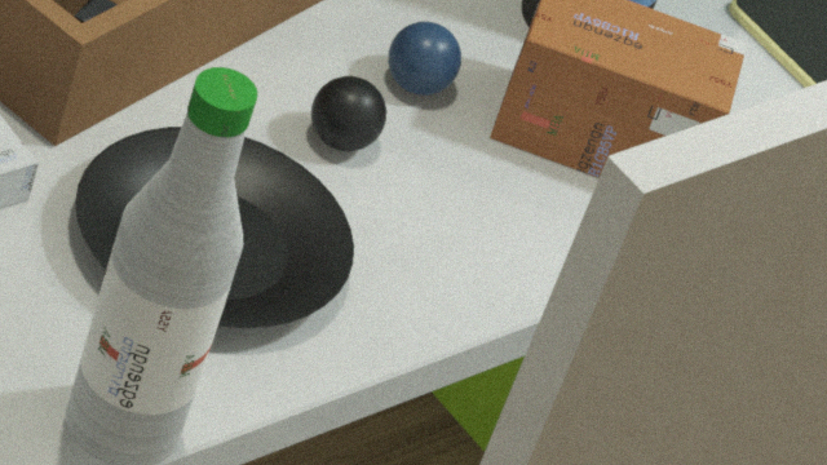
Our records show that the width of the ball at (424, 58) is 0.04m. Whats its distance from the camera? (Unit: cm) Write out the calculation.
Real size ~ 4.0 cm (given)
Edges: (388, 58), (460, 58)
Size in pixels = 460 - 388 = 72 px
Focal length ~ 3350 px
Distance = focal length * real size / size in pixels = 3350 * 4.0 / 72 = 186.1 cm
